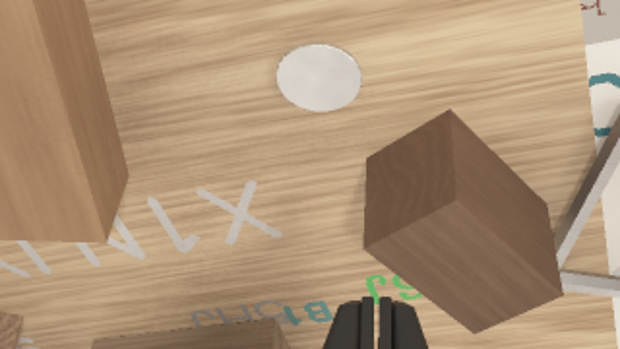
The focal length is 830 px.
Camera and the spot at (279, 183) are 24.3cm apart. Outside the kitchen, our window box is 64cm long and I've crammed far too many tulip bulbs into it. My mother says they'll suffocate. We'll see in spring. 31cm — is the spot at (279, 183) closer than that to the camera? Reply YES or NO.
YES.

